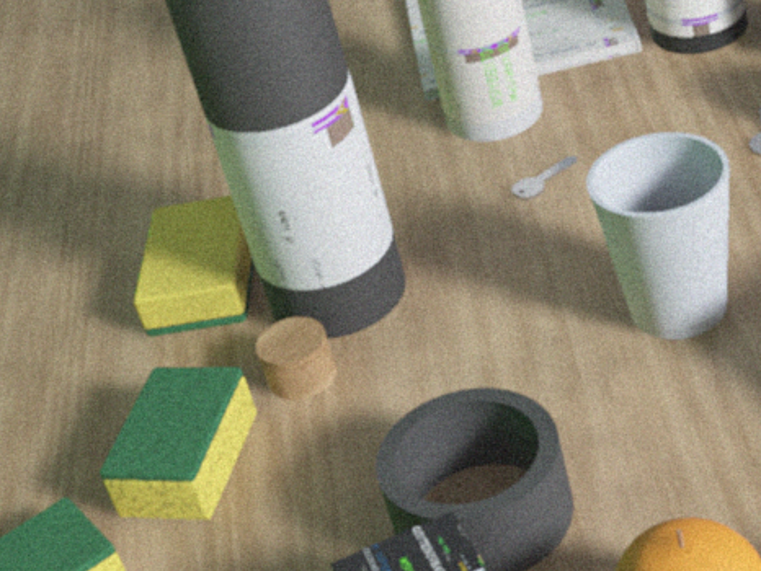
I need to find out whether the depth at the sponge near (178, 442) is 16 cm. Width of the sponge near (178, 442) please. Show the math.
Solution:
Distance from the camera ~ 100.1 cm
Endpoints: (128, 419), (232, 465)
Apparent size = sqrt((232 - 128)**2 + (465 - 419)**2) = 114 px
Focal length ~ 1760 px
Real size = distance from the camera * apparent size / focal length = 100.1 * 114 / 1760 = 6.5 cm
